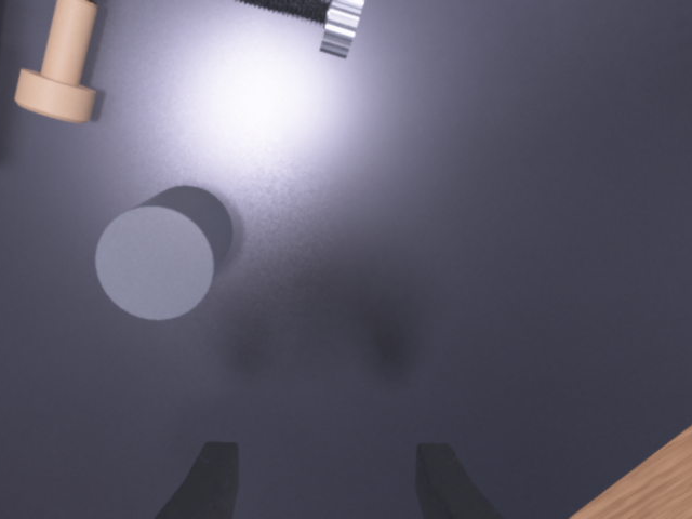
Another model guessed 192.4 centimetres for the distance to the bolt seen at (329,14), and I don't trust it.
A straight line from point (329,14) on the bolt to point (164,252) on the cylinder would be 7.2 centimetres long.
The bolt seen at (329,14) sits 15.5 centimetres from the camera.
